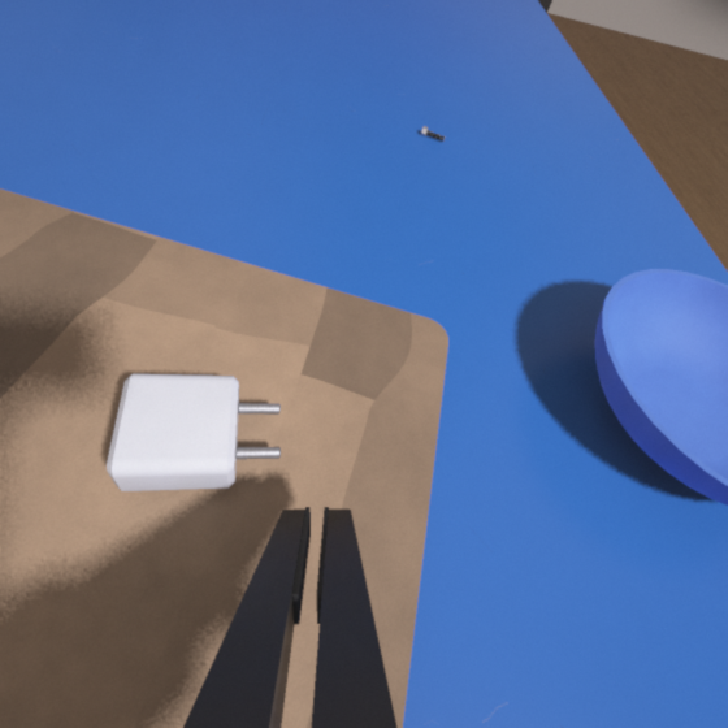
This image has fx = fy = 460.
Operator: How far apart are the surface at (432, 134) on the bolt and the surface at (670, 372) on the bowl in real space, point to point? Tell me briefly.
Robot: My estimate is 24.6 cm.
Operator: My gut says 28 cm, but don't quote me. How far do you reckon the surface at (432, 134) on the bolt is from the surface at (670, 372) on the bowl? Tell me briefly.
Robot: About 24.6 cm apart.
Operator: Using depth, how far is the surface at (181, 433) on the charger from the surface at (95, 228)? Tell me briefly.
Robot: Approximately 14.2 cm.
